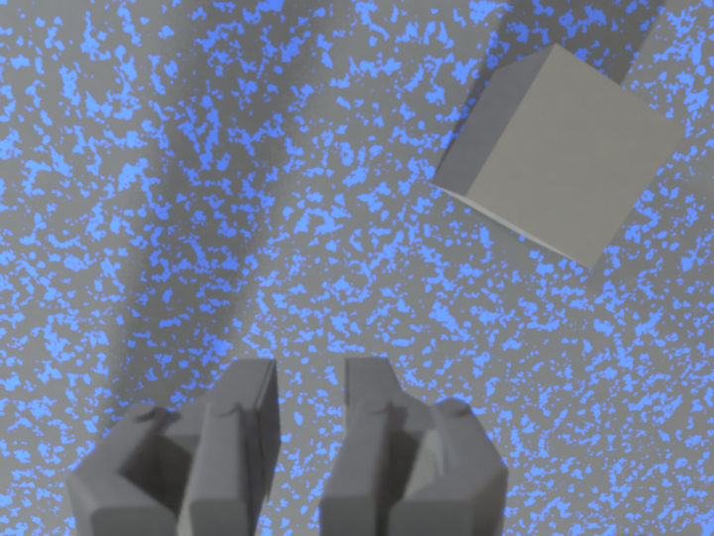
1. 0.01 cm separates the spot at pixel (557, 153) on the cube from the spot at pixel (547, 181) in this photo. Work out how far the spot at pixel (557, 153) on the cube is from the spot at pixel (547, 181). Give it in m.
About 0.01 meters, going by the photo. Is 0.01 cm a typo?
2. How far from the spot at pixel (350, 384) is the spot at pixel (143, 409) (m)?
About 0.041 meters
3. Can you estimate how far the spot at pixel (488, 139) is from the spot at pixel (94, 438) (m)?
About 0.246 meters
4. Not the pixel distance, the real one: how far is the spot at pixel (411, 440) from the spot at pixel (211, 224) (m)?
About 0.162 meters
